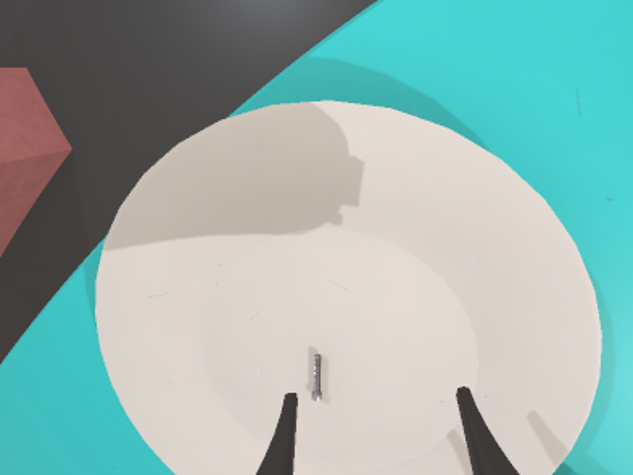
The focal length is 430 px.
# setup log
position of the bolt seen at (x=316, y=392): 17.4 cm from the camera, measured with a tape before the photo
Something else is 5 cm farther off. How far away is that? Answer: 22.4 cm
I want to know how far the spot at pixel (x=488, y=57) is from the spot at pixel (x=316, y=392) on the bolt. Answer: about 14.6 cm
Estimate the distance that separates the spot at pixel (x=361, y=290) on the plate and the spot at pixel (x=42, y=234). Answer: about 162.7 cm
